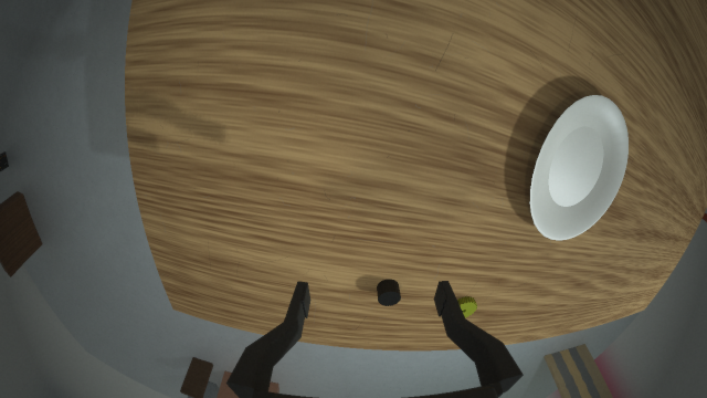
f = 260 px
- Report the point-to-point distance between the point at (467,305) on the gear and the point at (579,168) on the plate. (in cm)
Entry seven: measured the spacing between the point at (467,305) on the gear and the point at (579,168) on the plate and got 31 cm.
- It's 31 cm, as stated.
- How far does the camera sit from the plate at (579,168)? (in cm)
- 30.5 cm from the camera.
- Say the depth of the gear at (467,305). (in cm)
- That's 42.4 cm.
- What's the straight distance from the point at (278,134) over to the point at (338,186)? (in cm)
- It comes to 9.7 cm.
